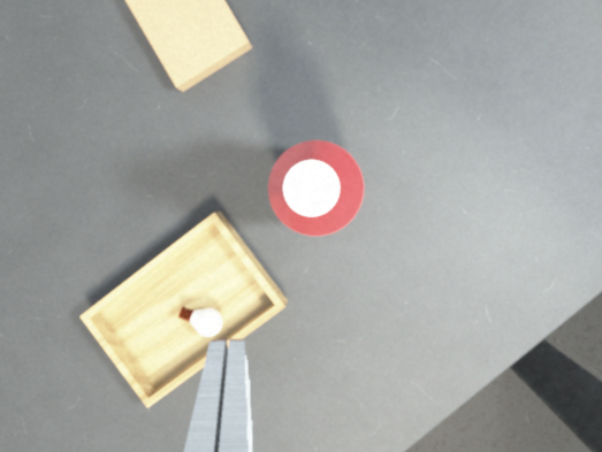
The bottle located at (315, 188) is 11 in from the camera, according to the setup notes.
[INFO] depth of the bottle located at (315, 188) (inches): 11
